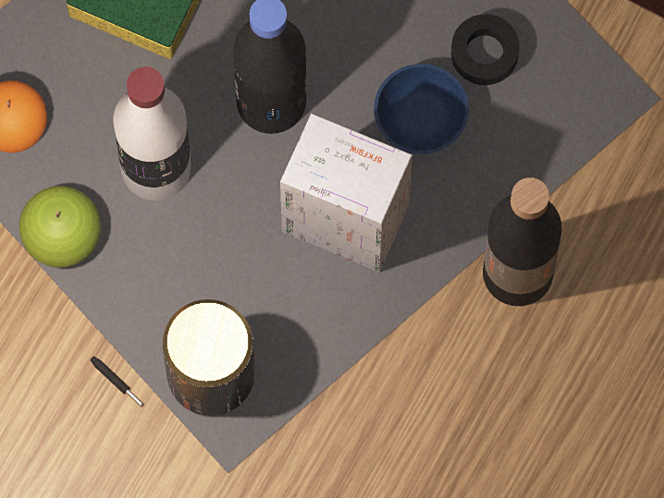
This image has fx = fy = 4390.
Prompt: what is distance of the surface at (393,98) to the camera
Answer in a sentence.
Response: Measured from the camera, the surface at (393,98) is 3.75 m away.

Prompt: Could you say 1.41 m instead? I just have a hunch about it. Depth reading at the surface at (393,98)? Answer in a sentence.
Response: The camera sees the surface at (393,98) at a depth of 3.75 m.

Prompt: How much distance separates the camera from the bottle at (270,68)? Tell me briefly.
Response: The bottle at (270,68) is at a depth of 3.6 m.

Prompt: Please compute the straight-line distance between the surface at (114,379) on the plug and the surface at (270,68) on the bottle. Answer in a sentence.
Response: A straight line from the surface at (114,379) on the plug to the surface at (270,68) on the bottle would be 0.3 m long.

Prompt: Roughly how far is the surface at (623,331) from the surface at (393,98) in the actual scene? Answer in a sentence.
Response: The distance from the surface at (623,331) to the surface at (393,98) is 0.28 m.

